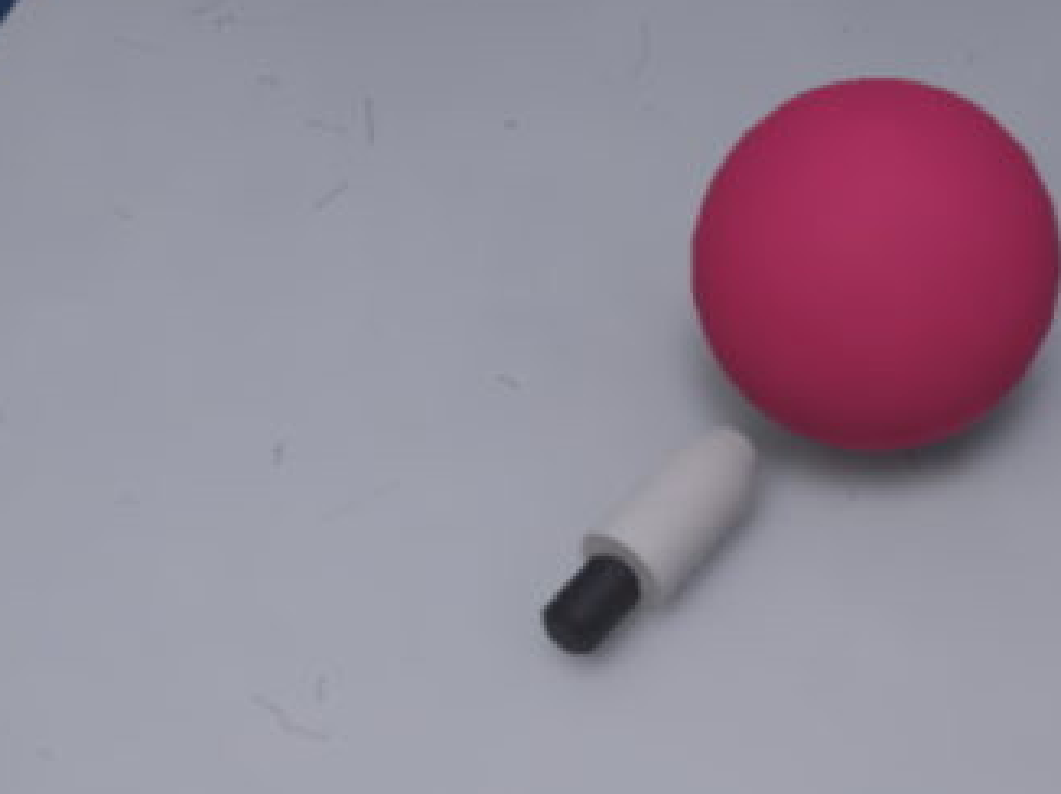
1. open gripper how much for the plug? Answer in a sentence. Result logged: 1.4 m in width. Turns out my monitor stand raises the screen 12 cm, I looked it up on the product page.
That 1.4 m doesn't fit this picture. I'd estimate 1.4 cm.
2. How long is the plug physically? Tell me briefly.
Looks like 4.3 cm.
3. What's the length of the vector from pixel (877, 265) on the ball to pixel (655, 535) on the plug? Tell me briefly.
Close to 5 cm.
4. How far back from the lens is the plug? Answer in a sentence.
I'd say 24.2 cm.
